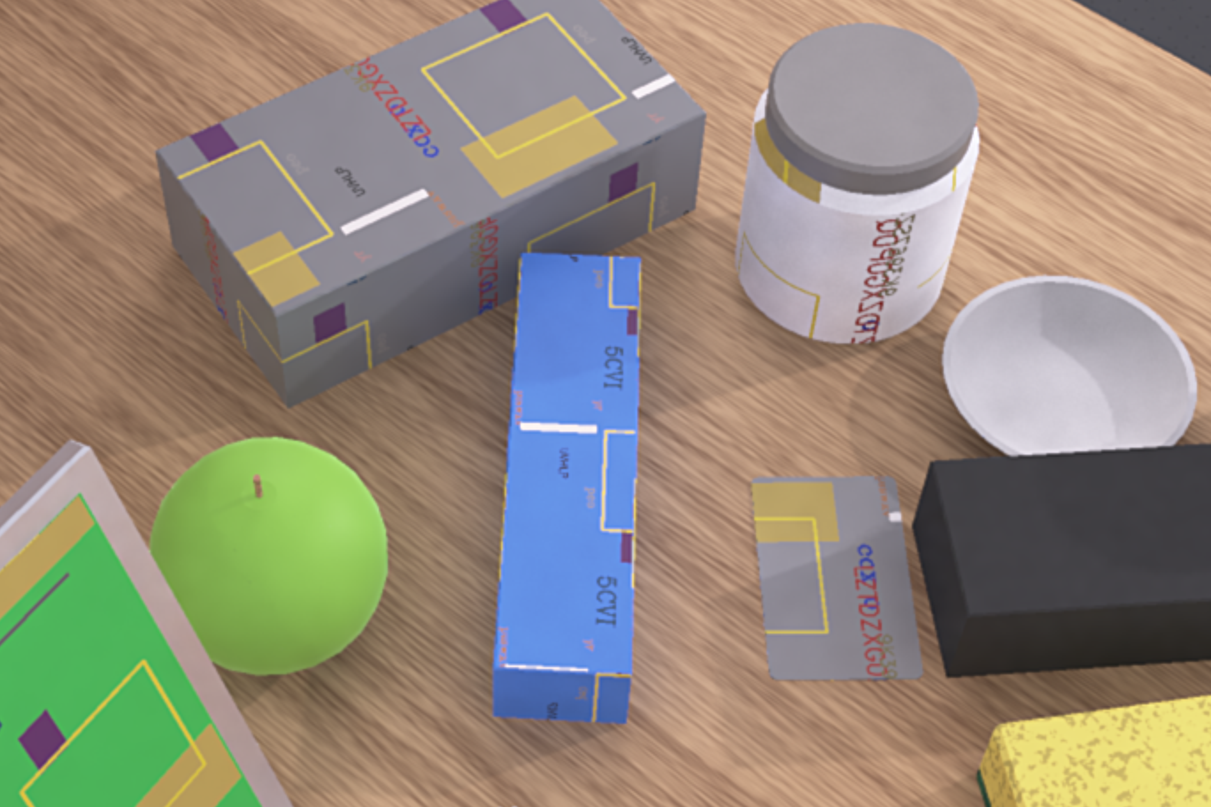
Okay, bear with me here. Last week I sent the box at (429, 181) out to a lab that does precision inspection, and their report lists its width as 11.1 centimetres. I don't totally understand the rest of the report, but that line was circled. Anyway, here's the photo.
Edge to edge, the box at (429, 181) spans 11.1 centimetres.
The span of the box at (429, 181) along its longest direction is 20.1 centimetres.
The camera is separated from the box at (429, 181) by 81.8 centimetres.
